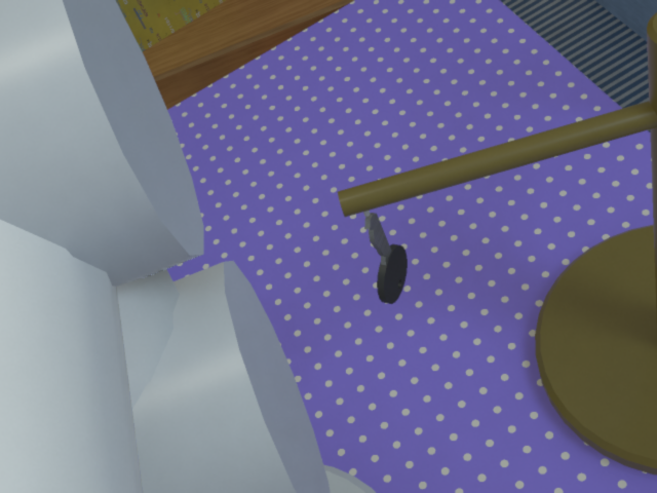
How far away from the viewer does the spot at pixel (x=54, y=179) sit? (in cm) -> about 24.9 cm
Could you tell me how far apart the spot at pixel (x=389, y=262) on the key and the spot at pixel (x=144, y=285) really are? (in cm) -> about 14.4 cm
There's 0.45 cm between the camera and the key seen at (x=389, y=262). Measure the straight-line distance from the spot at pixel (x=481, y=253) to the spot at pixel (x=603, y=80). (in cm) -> about 128 cm
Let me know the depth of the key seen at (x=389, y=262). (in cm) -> That 0.45 cm doesn't fit this picture. I'd estimate 42.2 cm.
